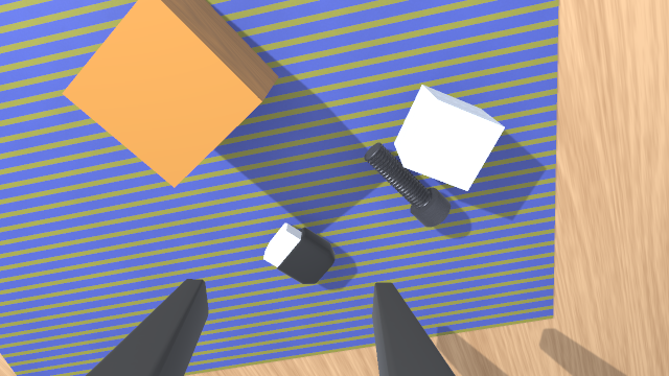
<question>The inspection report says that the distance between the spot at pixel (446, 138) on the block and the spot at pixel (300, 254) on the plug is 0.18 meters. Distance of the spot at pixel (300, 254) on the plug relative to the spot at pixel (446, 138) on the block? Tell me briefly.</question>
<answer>Based on your figure, 0.18 meters.</answer>
